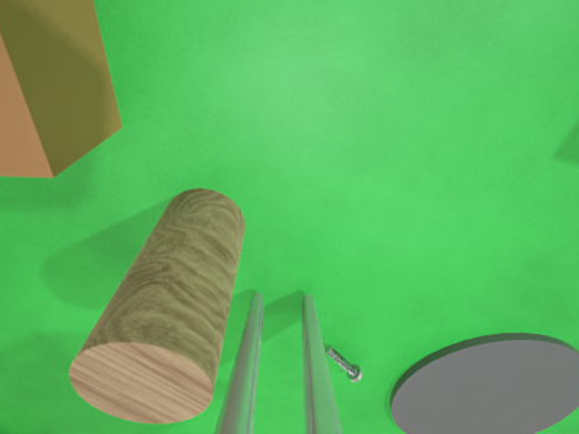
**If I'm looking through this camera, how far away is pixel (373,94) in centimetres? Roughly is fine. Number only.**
10

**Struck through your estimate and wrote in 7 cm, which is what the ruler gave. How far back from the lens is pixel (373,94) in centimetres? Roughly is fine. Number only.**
7

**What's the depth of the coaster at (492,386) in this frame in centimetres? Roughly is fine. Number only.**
12

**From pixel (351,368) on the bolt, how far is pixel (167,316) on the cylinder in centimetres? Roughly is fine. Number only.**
8

